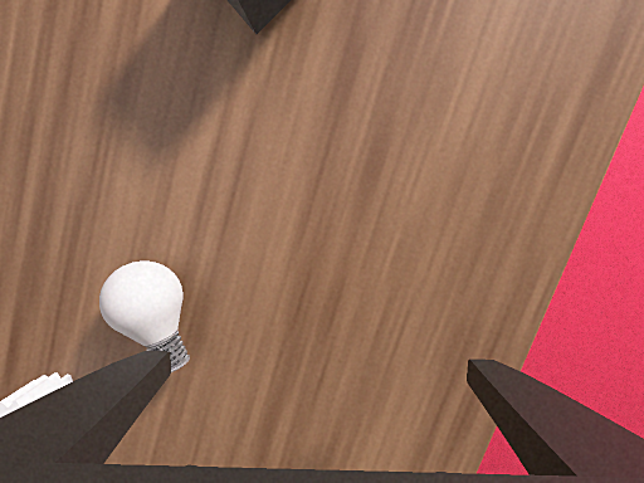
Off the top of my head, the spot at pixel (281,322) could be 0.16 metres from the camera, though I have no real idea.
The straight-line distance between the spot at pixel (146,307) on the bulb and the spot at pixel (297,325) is 0.063 metres.
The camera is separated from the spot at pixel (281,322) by 0.158 metres.
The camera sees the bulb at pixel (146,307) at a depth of 0.13 metres.
